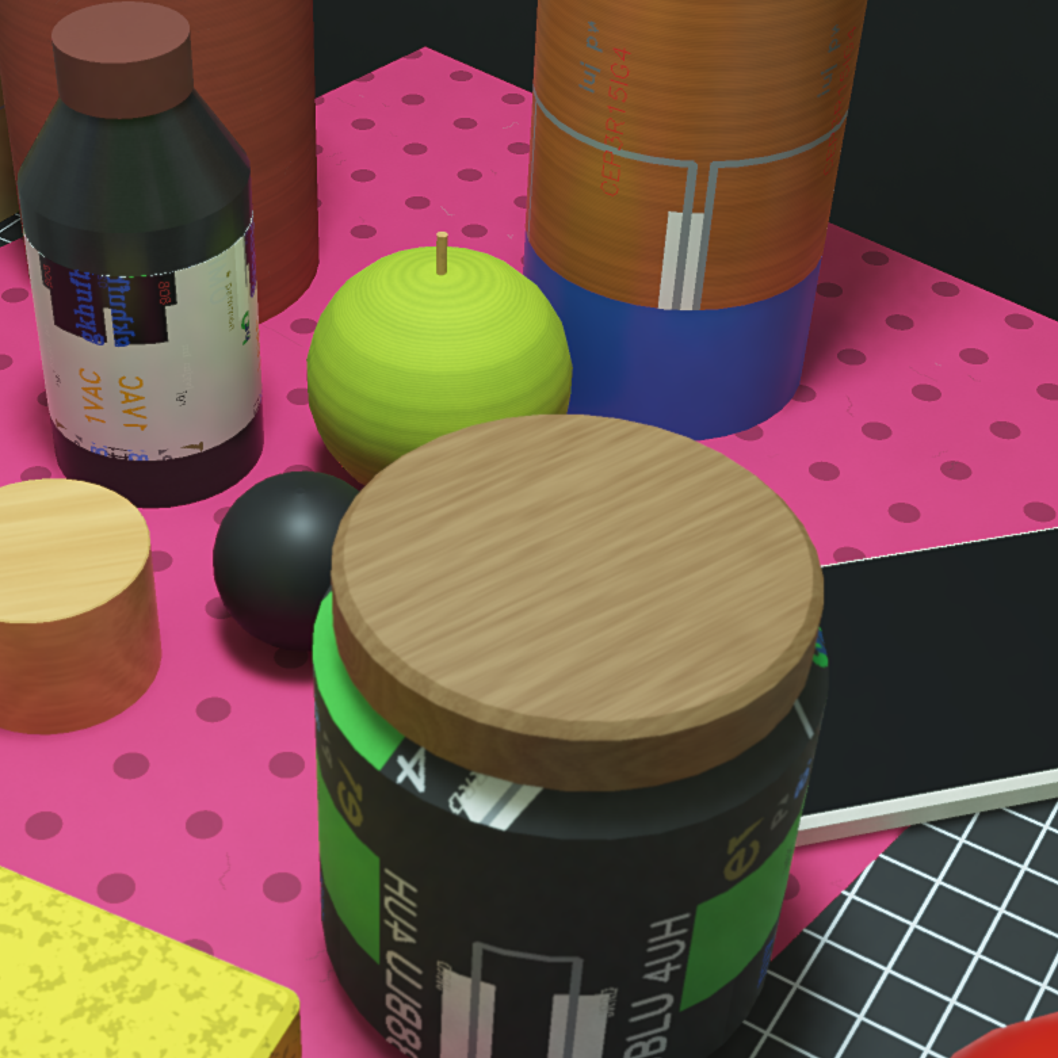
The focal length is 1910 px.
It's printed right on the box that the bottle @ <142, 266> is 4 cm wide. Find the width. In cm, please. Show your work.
True span = 4.0 cm (your figure)
There's nothing to calculate: the width is 4.0 cm.
